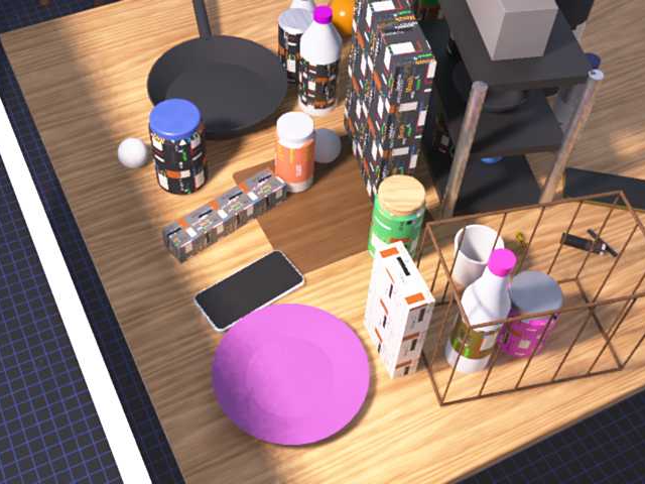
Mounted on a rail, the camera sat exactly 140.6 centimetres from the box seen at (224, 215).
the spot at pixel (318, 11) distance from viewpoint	146.8 centimetres
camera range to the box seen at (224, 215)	140.6 centimetres
